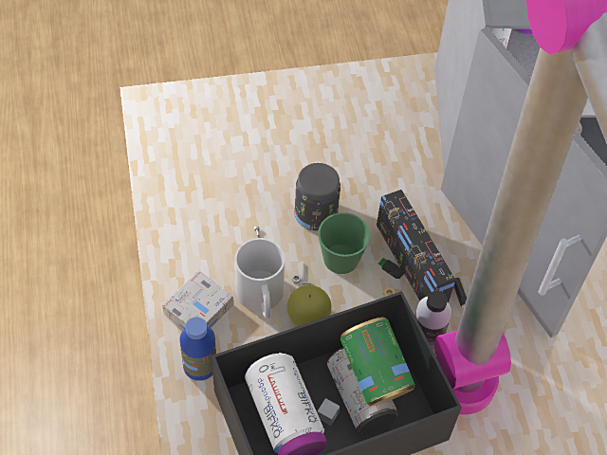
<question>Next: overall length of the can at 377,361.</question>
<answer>0.11 metres</answer>
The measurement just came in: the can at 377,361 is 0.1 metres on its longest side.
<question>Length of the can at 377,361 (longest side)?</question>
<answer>0.1 metres</answer>
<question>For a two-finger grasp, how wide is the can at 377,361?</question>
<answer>0.06 metres</answer>
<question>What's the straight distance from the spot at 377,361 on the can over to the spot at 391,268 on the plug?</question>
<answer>0.25 metres</answer>
